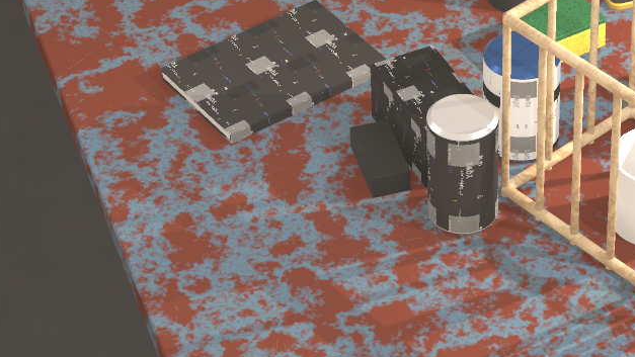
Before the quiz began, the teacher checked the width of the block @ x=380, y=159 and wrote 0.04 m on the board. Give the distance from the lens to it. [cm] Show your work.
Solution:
True size = 4.0 cm (as stated)
Edges: (359, 167), (400, 149)
Size in pixels = √((400 − 359)² + (167 − 149)²) = 45 px
Focal length ≈ 2460 px
Distance from the camera = focal length × true size ÷ size in pixels = 2460 × 4.0 ÷ 45 = 218.7 cm
